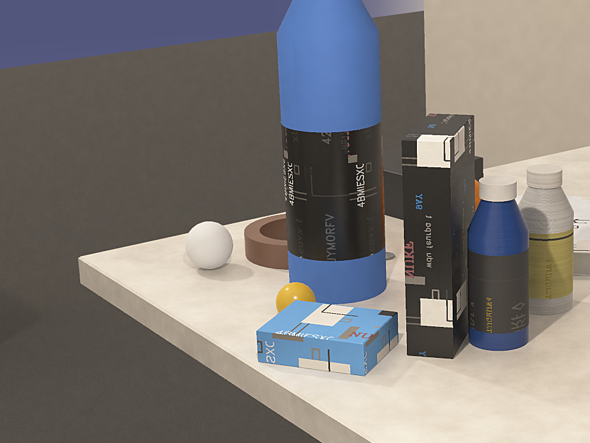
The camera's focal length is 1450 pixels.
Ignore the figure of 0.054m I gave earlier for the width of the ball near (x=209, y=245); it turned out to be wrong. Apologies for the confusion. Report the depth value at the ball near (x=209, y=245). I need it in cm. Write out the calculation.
Physical size ≈ 4.4 cm
Edges: (188, 234), (230, 255)
Size in the image = sqrt((230 - 188)^2 + (255 - 234)^2) = 47 px
Distance from the camera = focal length * physical size / size in the image = 1450 * 4.4 / 47 = 135.7 cm
